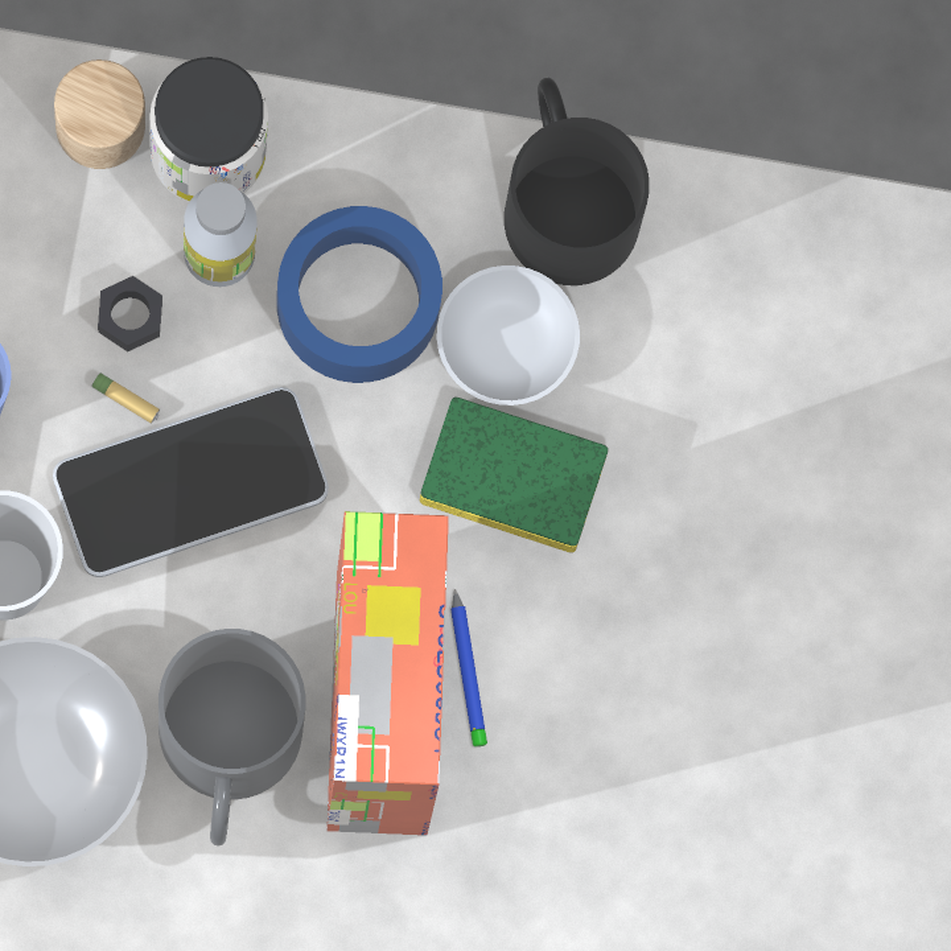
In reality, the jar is 7 cm wide.
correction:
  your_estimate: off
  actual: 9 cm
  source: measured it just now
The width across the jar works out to 9 cm.
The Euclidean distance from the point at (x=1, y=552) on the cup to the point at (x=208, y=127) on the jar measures 37 cm.
